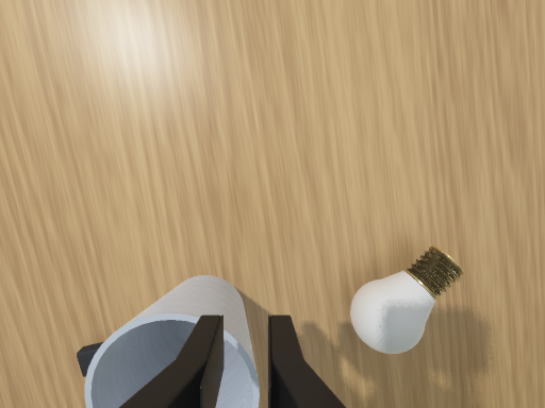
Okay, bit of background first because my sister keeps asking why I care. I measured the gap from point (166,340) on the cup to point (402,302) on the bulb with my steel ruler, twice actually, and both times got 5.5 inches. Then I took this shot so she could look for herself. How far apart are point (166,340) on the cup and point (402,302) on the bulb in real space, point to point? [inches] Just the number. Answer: 5.5
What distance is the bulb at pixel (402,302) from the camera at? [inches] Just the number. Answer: 6.3
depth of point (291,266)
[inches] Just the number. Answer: 7.6
